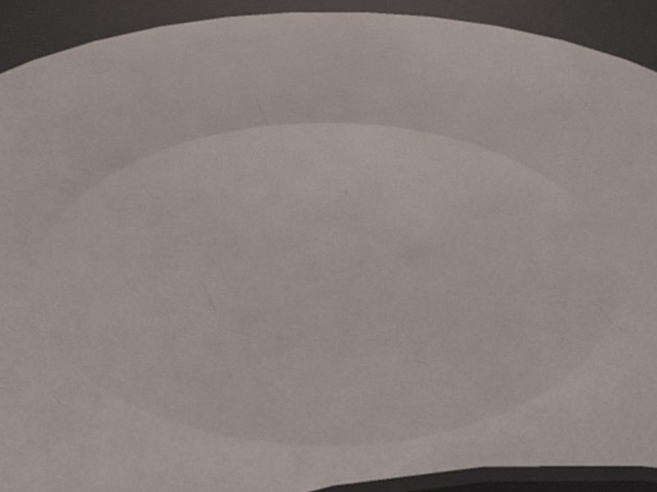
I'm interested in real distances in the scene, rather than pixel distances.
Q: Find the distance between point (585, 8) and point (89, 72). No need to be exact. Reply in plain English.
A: Around 0.16 m, point to point.
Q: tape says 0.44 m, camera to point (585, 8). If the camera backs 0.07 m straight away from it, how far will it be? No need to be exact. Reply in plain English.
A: It works out to 0.51 m.
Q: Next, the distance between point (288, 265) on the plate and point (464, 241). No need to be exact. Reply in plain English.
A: It comes to 0.04 m.
